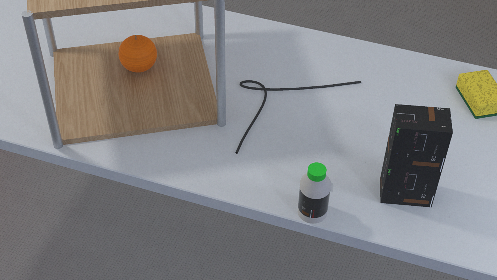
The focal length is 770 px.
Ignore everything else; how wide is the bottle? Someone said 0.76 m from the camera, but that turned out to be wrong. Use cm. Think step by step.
Depth ≈ 125.2 cm
Edge pixels: (299, 191), (329, 194)
Apparent size = √((329 - 299)² + (194 - 191)²) = 30 px
Physical size = depth × apparent size / focal length = 125.2 × 30 / 770 = 4.9 cm
